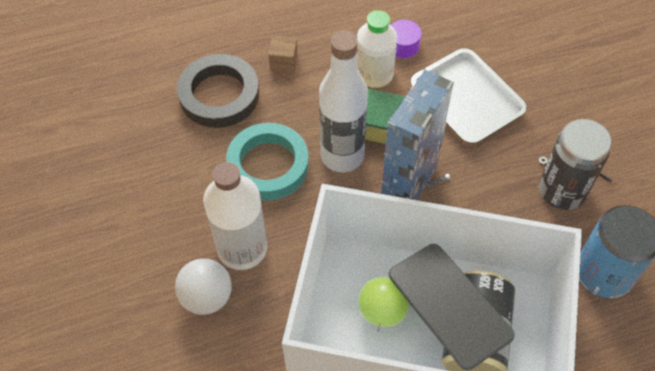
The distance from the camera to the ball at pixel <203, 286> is 930 mm.
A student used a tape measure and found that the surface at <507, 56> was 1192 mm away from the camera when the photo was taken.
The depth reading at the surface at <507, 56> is 1192 mm.
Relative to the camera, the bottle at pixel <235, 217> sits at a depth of 904 mm.
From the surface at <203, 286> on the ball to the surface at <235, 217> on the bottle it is 95 mm.
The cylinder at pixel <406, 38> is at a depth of 1173 mm.
